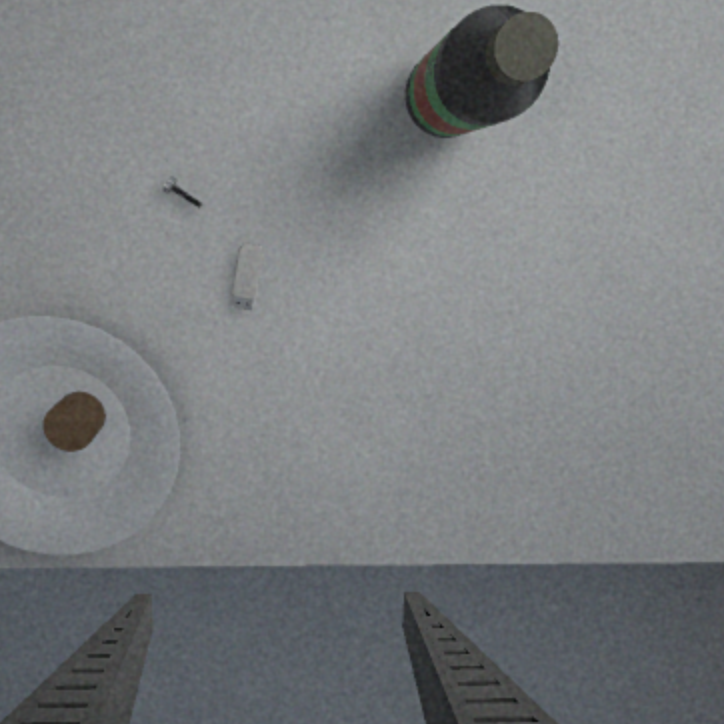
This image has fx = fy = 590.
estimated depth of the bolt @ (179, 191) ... 16 inches
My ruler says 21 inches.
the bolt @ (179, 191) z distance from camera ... 21 inches
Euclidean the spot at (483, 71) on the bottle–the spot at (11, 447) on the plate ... 22 inches
